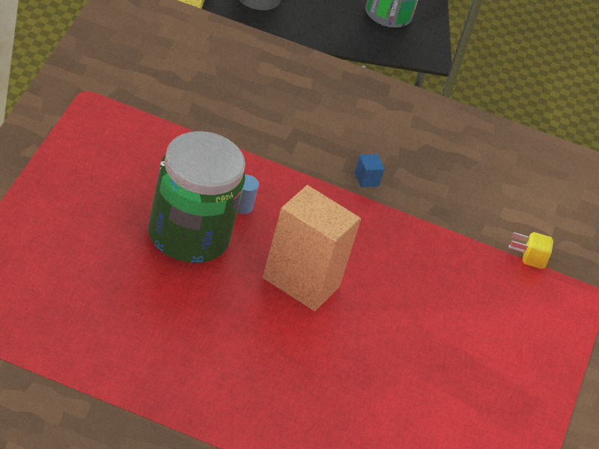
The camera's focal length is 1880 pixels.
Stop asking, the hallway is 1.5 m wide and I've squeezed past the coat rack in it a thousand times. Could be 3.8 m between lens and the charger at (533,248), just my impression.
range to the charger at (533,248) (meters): 1.9
